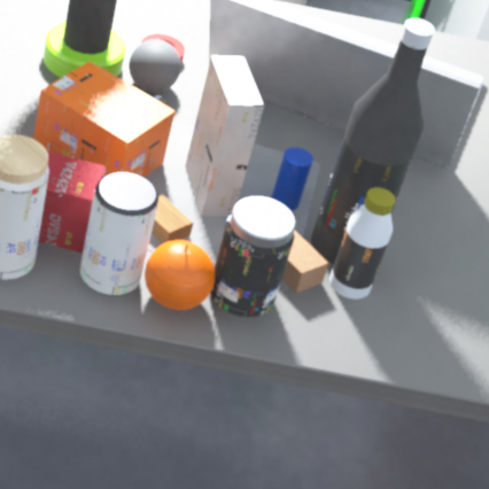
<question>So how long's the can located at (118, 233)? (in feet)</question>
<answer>Roughly 0.4 feet.</answer>
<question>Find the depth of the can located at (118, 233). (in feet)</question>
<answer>Roughly 4.7 feet.</answer>
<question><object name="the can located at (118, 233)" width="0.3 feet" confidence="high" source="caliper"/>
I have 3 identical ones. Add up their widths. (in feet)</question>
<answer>0.9 feet.</answer>
